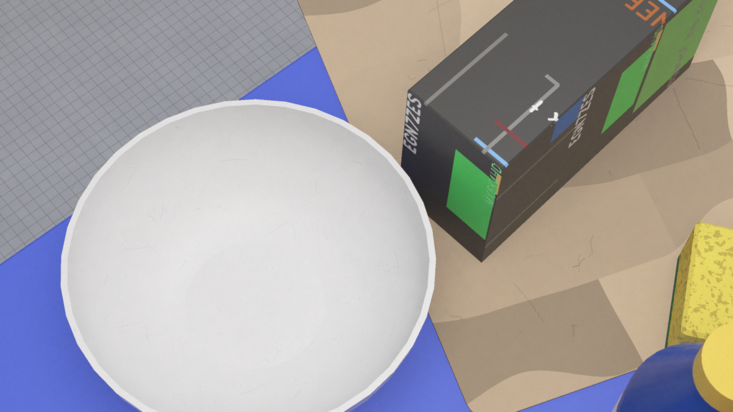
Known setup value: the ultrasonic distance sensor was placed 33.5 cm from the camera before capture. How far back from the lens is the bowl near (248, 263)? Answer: 67.9 cm
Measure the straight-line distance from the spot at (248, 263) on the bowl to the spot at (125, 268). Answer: 6.3 cm
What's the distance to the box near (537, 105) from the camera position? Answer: 61.3 cm
